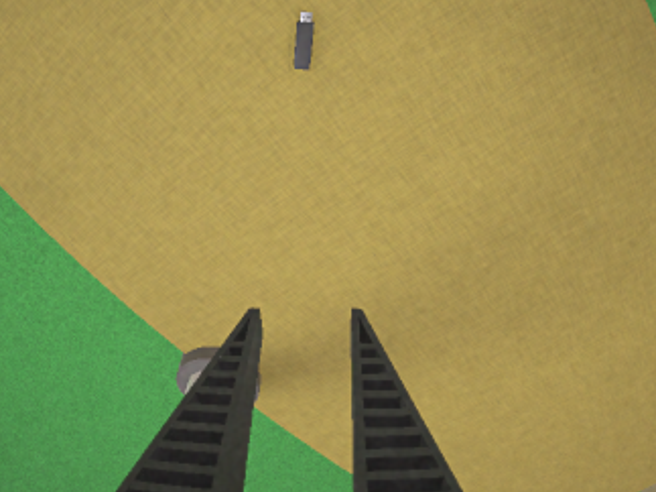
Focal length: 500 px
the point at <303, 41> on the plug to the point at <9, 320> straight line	168.9 centimeters
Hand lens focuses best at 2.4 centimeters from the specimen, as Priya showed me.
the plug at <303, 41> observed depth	31.7 centimeters
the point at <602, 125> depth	35.1 centimeters
